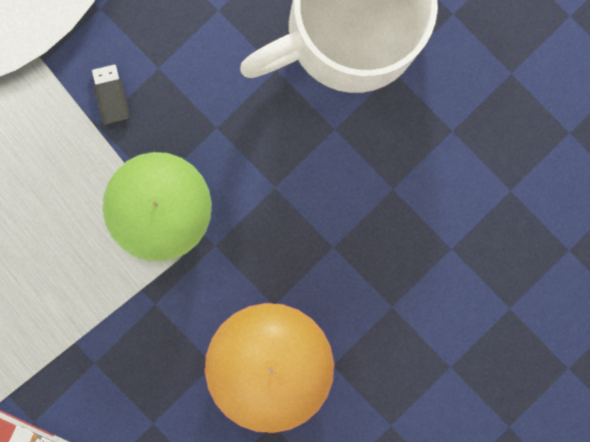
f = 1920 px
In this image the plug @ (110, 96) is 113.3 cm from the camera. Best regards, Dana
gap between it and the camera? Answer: I'll go with the given 113.3 cm.
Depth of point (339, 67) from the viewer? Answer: That's 106.5 cm.
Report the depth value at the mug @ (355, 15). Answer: The camera is 114.7 cm from the mug @ (355, 15).
